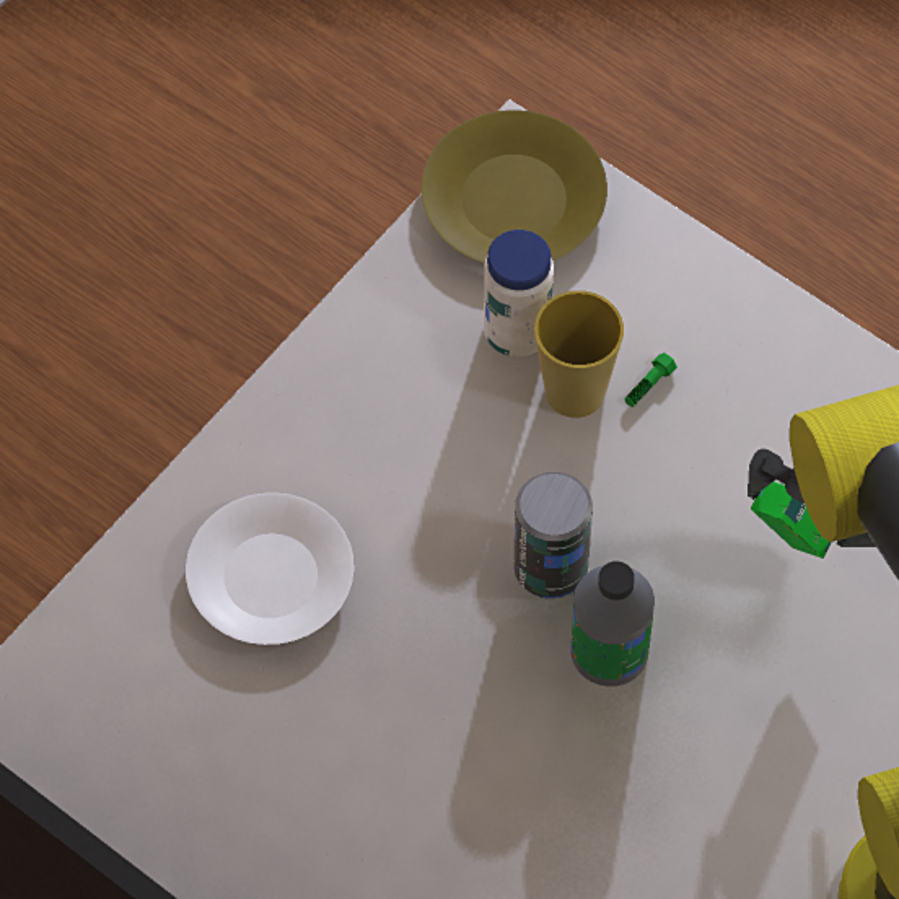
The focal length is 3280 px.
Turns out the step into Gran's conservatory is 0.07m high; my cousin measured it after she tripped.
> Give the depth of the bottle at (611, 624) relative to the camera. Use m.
~2.74m
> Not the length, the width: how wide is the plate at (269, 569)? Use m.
~0.15m
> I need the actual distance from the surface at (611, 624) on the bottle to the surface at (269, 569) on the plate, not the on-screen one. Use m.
~0.33m
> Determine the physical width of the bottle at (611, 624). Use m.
~0.06m
